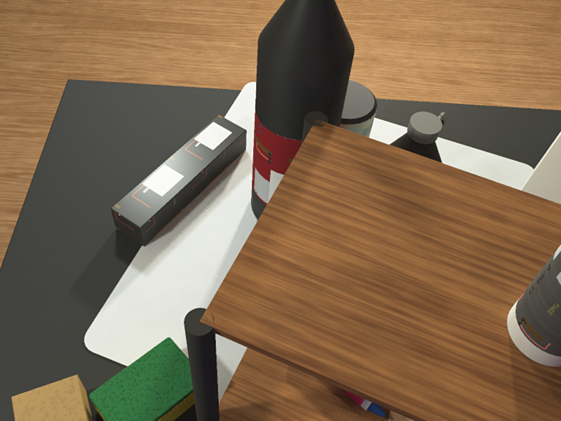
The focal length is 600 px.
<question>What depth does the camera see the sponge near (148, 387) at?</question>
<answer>53.7 centimeters</answer>
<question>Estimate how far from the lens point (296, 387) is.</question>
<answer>57.6 centimeters</answer>
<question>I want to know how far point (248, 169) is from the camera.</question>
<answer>75.1 centimeters</answer>
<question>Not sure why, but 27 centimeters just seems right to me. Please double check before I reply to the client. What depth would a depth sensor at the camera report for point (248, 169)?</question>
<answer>75.1 centimeters</answer>
